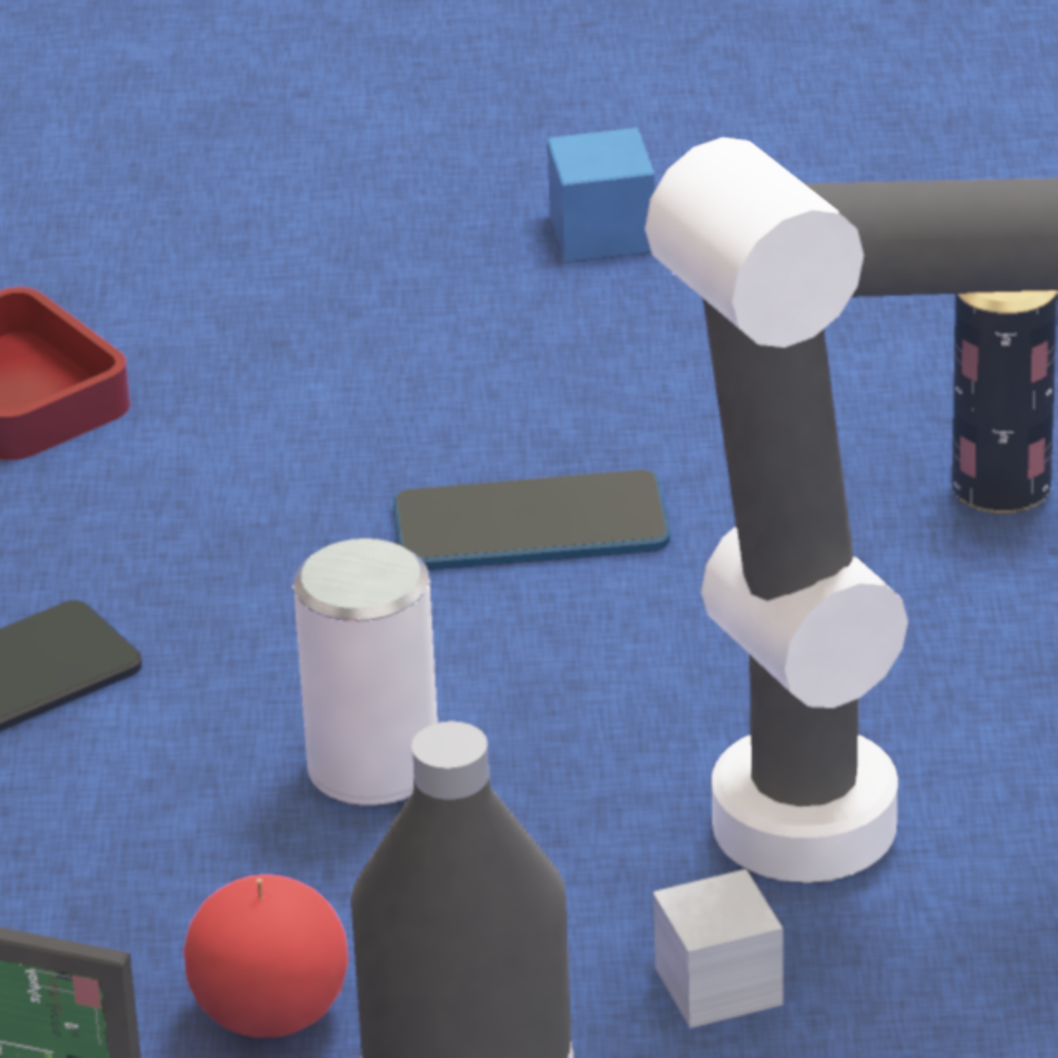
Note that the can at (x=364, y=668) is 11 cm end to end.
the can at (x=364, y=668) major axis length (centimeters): 11
